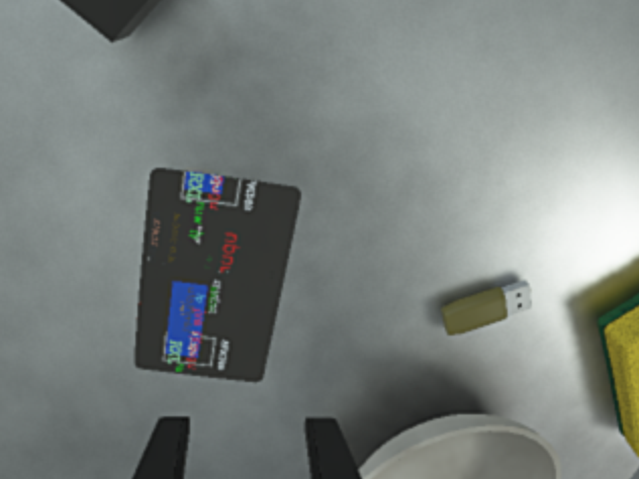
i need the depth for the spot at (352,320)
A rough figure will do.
Approximately 23 centimetres.

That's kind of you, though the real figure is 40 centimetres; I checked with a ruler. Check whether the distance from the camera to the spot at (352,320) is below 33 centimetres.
No.

